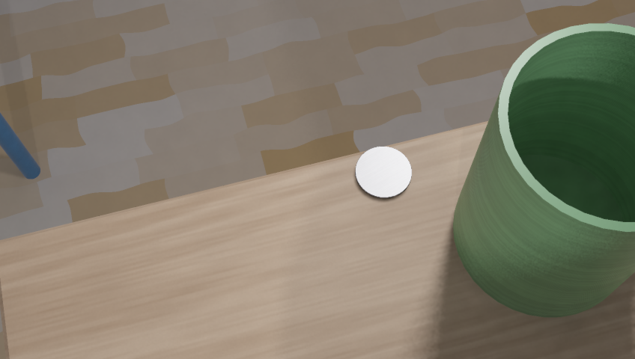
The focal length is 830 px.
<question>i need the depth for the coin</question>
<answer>35.6 centimeters</answer>
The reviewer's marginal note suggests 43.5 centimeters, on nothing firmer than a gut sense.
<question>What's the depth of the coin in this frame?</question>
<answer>35.6 centimeters</answer>
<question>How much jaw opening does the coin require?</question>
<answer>2.4 centimeters</answer>
